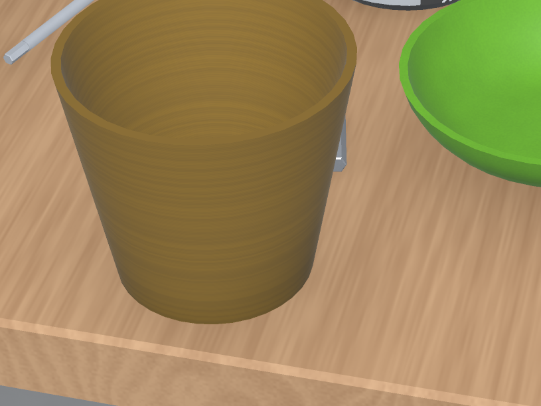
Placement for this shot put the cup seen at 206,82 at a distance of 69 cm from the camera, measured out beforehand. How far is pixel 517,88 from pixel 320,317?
16 cm

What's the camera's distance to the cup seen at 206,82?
69 cm

